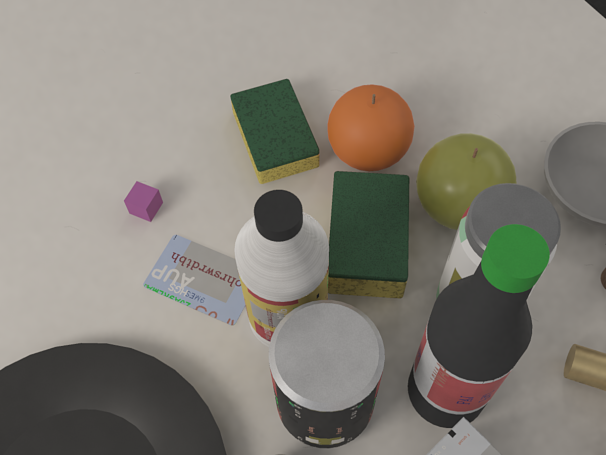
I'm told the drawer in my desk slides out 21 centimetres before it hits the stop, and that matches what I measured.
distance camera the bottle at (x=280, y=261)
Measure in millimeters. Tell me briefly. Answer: Looks like 468 mm.
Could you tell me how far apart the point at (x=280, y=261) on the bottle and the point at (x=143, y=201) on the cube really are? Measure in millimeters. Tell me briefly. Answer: Straight line: 203 mm.
